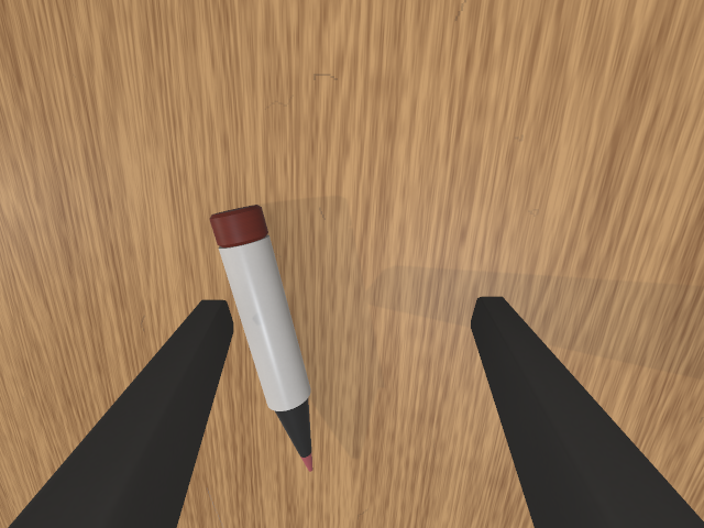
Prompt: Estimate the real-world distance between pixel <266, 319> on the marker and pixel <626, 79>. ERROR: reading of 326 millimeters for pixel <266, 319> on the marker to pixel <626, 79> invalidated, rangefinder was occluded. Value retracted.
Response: 112 millimeters

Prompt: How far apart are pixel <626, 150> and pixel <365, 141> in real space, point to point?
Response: 66 millimeters

